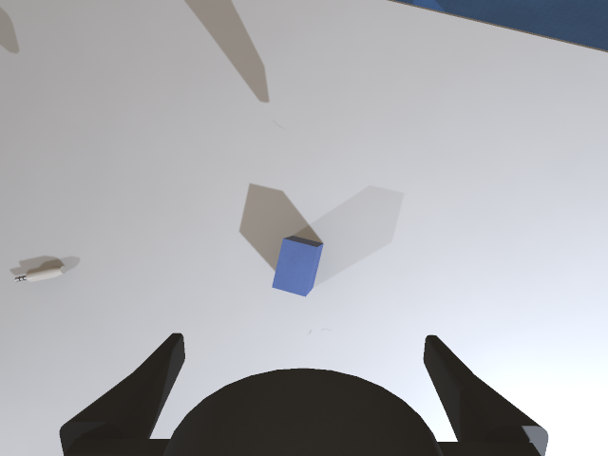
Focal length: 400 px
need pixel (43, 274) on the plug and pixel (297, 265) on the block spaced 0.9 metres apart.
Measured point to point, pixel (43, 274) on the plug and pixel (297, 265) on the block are 0.199 metres apart.
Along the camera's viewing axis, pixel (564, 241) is 0.236 metres out.
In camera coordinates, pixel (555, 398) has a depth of 0.241 metres.
